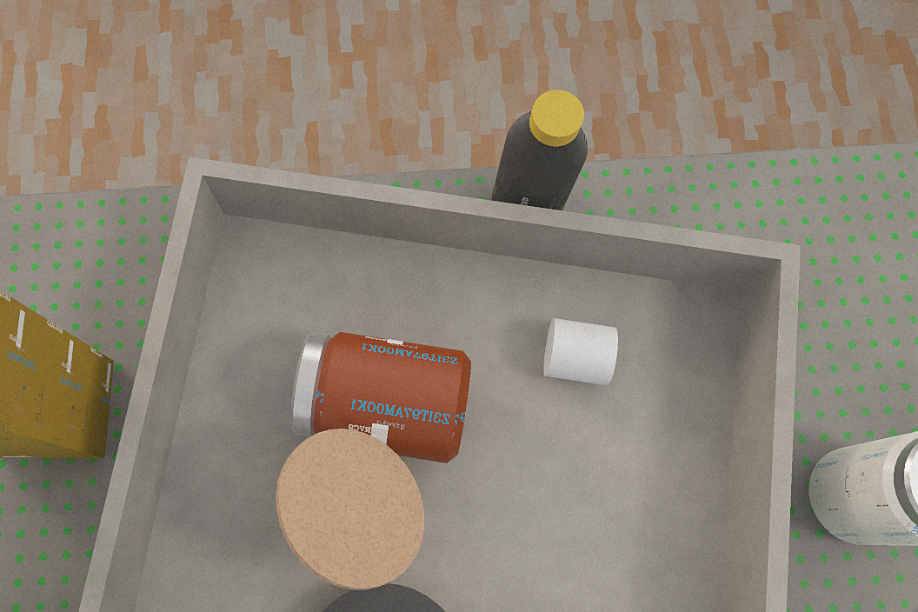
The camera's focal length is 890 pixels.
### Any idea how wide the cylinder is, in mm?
46mm.

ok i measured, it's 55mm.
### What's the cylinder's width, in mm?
55mm.

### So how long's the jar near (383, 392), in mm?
128mm.

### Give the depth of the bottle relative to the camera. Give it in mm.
642mm.

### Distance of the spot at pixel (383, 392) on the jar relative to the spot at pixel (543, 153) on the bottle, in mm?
209mm.

